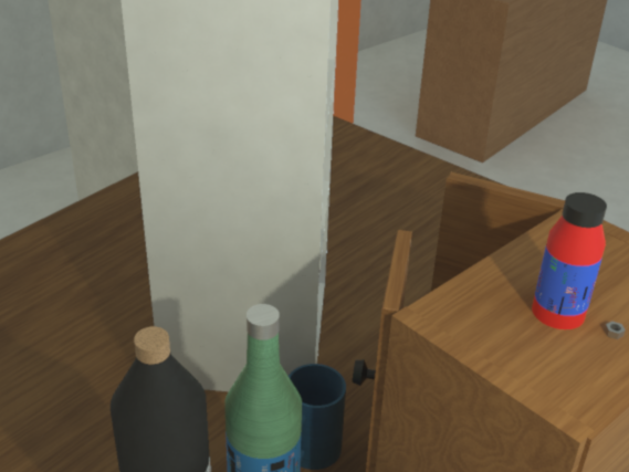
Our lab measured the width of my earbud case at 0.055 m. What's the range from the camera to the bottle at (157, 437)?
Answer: Roughly 0.722 m
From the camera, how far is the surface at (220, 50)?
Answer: Roughly 0.809 m
